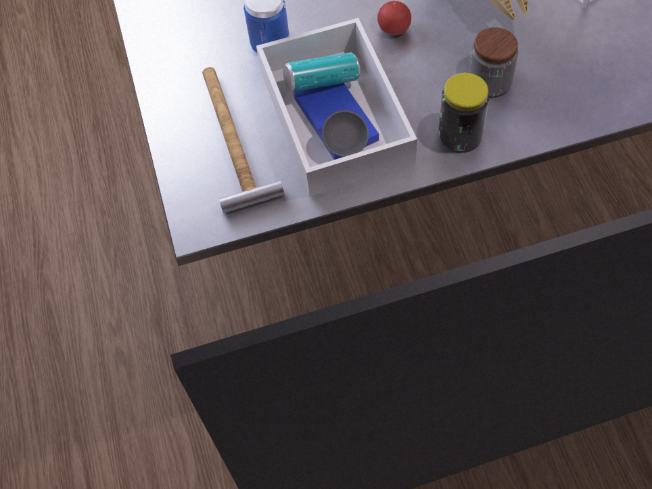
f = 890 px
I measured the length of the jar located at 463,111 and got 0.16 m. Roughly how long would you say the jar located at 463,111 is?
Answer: 0.16 m
